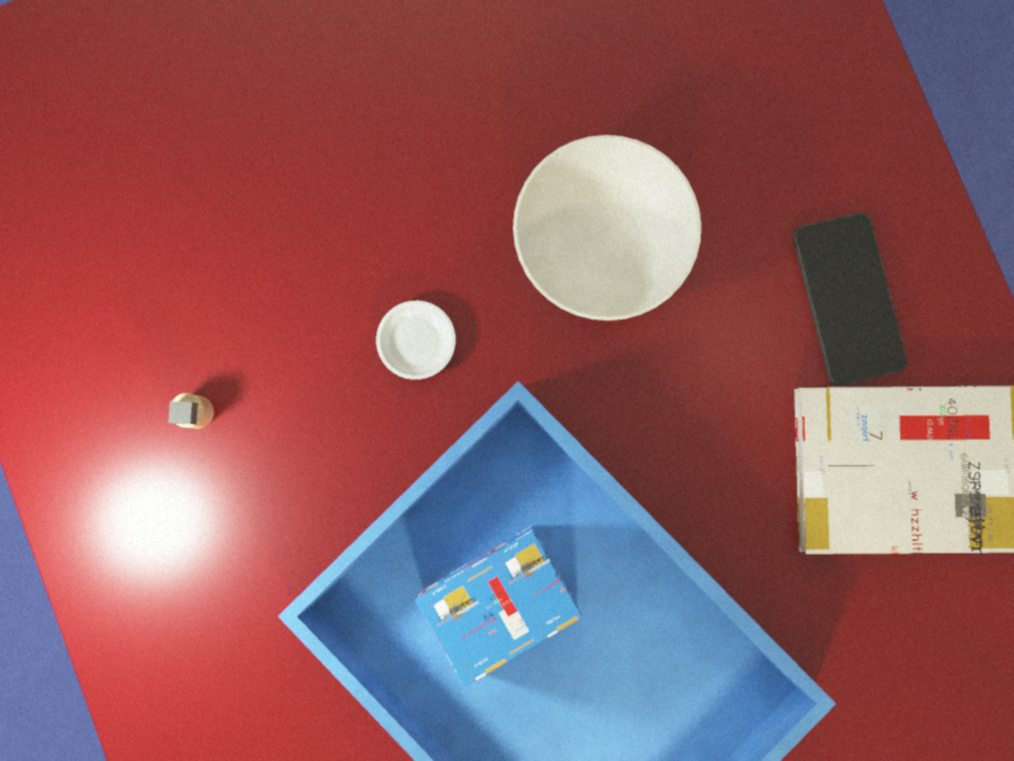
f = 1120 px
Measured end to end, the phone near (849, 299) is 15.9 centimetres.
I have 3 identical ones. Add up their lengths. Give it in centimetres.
47.7 centimetres

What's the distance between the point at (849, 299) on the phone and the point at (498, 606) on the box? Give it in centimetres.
45 centimetres

